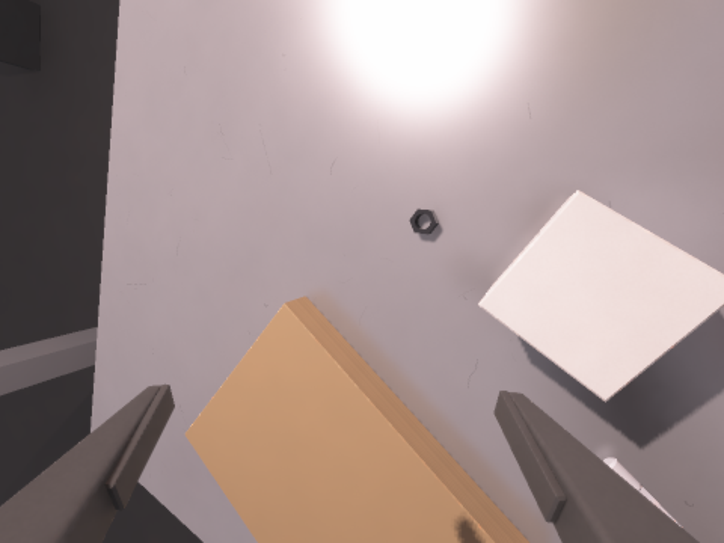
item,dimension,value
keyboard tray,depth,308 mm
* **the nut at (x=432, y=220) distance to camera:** 204 mm
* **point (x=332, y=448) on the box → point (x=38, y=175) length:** 2640 mm
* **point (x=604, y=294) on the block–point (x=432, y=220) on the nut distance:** 88 mm
